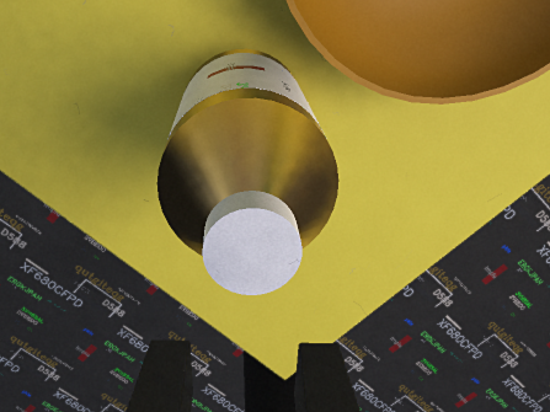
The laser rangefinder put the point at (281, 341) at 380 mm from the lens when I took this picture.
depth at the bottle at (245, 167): 174 mm
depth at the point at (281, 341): 380 mm
